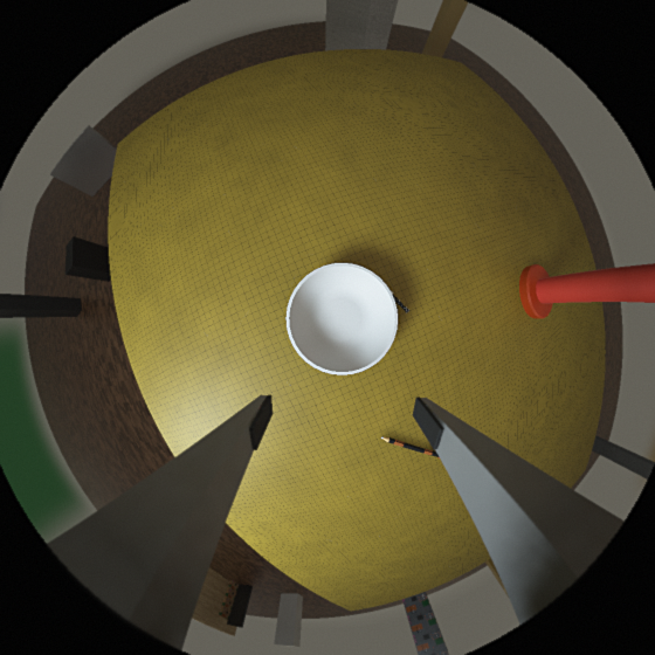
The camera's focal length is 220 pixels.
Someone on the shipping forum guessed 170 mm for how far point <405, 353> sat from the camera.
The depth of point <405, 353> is 253 mm.
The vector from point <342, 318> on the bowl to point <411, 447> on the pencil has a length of 195 mm.
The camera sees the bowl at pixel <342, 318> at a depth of 246 mm.
